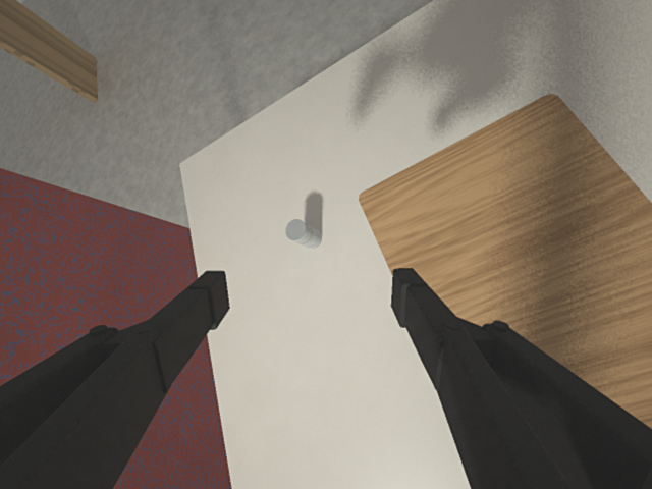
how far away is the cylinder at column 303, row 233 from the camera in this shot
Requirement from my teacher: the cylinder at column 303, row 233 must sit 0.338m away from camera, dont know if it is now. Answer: about 0.342m
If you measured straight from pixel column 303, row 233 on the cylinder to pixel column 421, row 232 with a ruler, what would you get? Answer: about 0.144m
